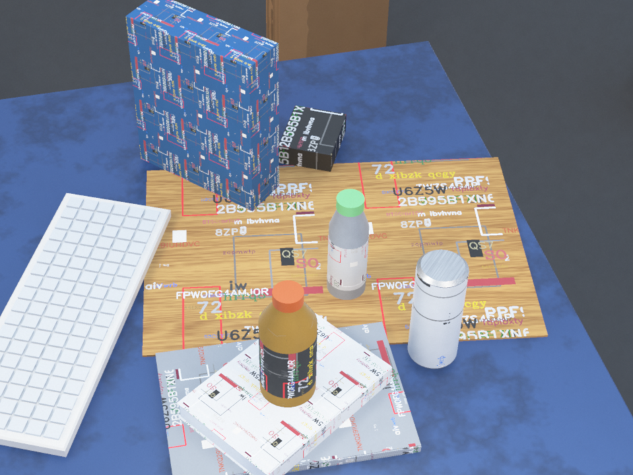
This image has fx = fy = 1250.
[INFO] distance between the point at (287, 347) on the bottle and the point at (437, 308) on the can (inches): 7
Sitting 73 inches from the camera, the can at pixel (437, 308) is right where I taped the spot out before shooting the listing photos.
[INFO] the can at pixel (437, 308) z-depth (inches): 73
